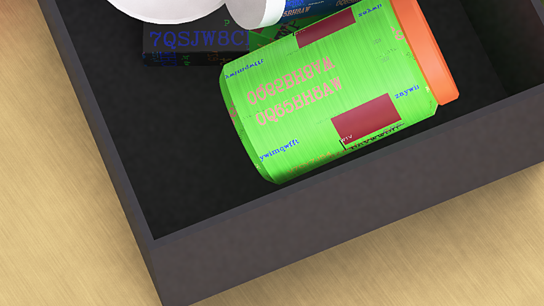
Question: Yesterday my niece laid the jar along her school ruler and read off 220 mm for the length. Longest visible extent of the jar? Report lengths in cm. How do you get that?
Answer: Real size ≈ 22.0 cm (from the question)
So the length is 22.0 cm.
